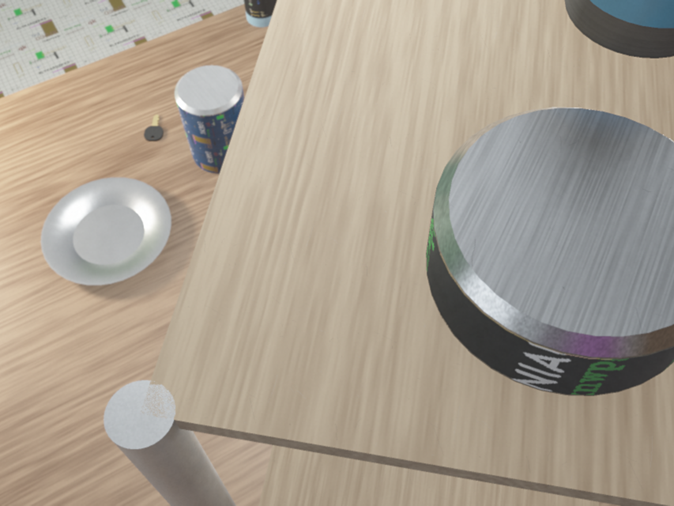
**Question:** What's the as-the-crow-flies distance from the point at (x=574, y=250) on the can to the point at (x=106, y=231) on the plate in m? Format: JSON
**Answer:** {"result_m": 0.72}

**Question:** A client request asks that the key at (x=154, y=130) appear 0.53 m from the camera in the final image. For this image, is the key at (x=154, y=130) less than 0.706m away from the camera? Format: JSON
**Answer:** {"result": false}

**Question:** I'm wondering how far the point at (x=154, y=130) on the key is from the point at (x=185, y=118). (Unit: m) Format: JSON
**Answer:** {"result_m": 0.121}

